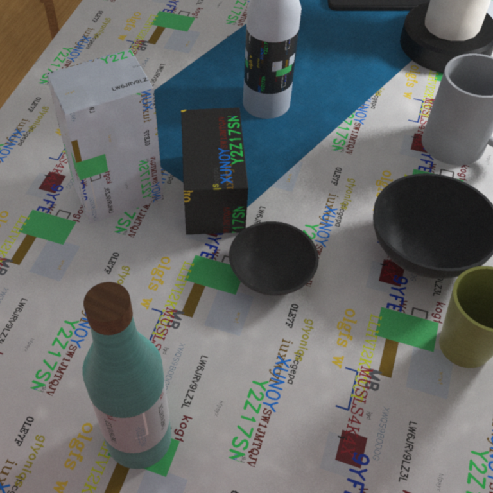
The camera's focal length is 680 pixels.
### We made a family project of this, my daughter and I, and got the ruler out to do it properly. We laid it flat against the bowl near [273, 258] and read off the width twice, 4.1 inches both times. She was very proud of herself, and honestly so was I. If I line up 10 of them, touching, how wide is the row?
41 inches

